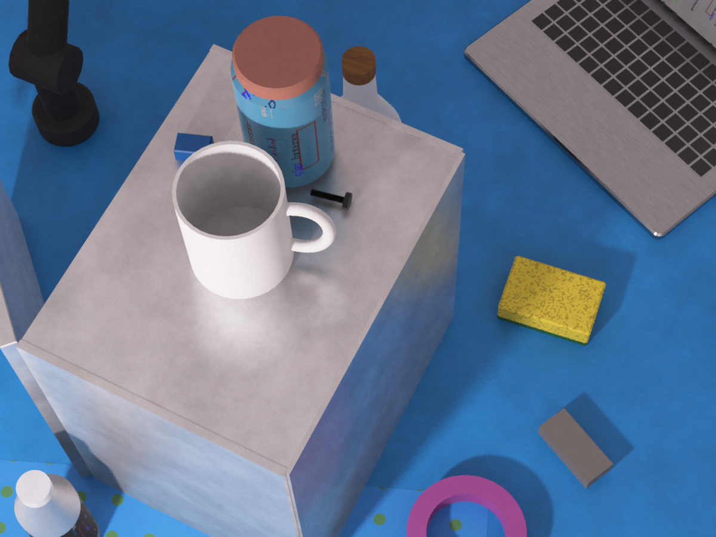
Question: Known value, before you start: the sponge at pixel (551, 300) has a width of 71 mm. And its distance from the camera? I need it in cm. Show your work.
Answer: Physical size ≈ 7.1 cm (as stated)
Edges: (505, 286), (596, 314)
Apparent size = √((596 - 505)² + (314 - 286)²) = 95 px
Focal length ≈ 1490 px
Distance from the camera = focal length × physical size / apparent size = 1490 × 7.1 / 95 = 111.4 cm
